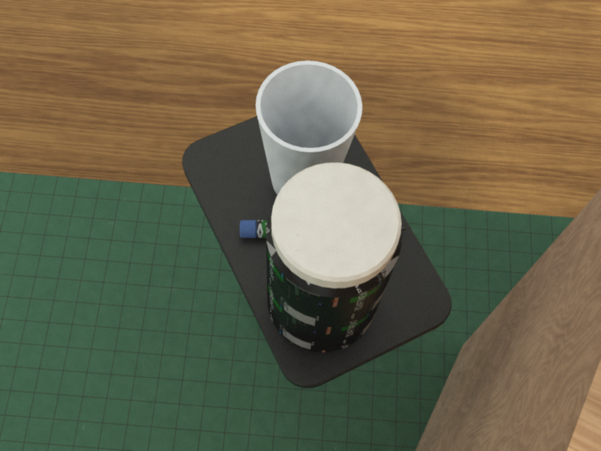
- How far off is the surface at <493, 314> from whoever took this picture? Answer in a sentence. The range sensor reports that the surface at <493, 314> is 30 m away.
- 30 m can't be right. It looks like about 0.624 m.
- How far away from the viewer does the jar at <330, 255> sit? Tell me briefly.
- 0.435 m from the camera.
